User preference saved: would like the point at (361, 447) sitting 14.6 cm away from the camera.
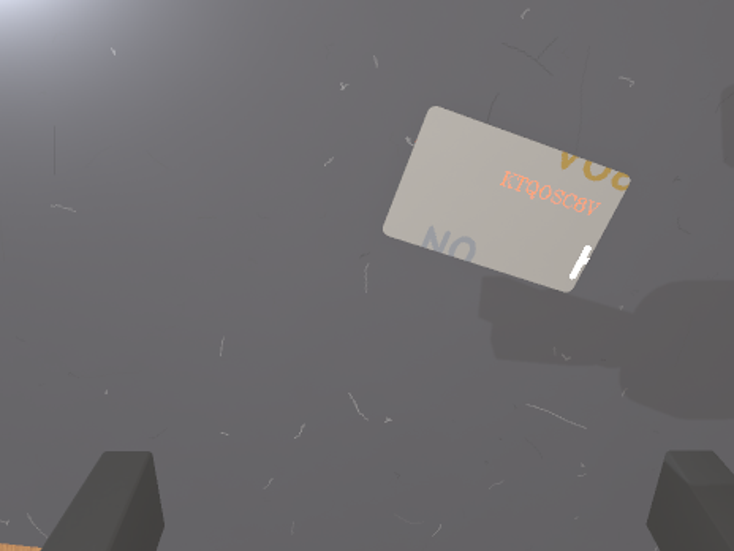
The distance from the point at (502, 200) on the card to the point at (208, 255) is 12 cm.
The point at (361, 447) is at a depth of 29.5 cm.
